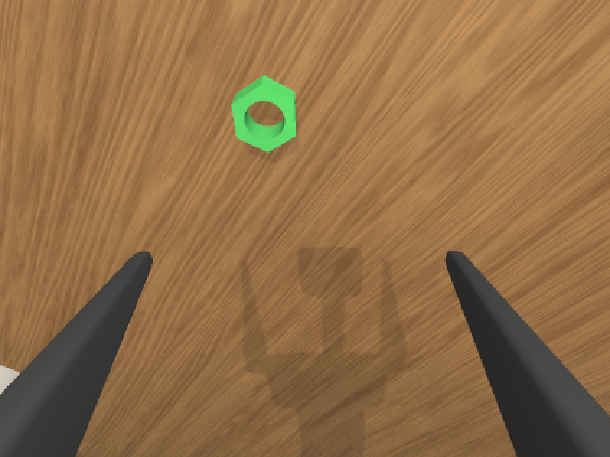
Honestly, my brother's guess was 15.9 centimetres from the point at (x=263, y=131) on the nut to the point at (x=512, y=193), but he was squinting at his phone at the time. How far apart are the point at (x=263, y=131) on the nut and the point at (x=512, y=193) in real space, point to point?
About 13.5 centimetres.
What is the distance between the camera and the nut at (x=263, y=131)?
Somewhere near 15.4 centimetres.
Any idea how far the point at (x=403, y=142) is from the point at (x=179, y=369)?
Just about 25.5 centimetres.
